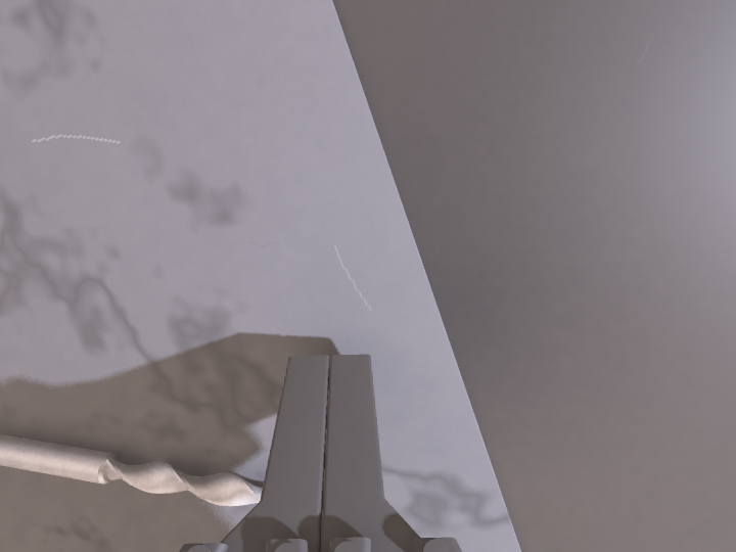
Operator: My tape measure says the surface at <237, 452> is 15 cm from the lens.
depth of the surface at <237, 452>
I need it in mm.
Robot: 150 mm.
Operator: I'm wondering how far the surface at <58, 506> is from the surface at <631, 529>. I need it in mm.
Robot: Approx. 190 mm.
